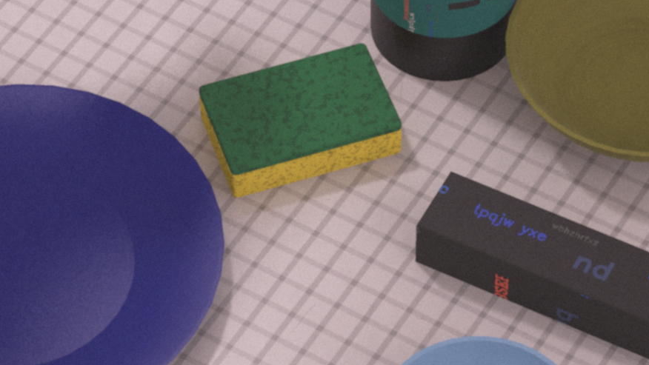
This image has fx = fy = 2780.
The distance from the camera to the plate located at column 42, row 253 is 1.6 meters.
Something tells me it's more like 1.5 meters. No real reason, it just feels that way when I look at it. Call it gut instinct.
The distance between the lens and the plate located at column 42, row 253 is 1.6 meters.
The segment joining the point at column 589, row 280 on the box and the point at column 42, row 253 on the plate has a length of 0.3 meters.
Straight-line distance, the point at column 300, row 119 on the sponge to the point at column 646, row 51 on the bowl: 0.2 meters.
